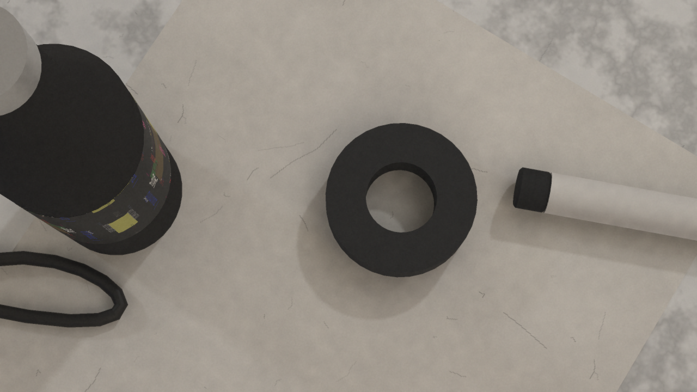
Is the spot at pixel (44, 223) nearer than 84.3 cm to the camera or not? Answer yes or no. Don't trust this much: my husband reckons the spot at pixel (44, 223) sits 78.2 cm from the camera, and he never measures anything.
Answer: Yes
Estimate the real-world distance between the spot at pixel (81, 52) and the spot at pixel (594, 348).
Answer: 27.1 cm
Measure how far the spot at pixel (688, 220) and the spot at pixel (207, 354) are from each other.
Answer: 22.5 cm
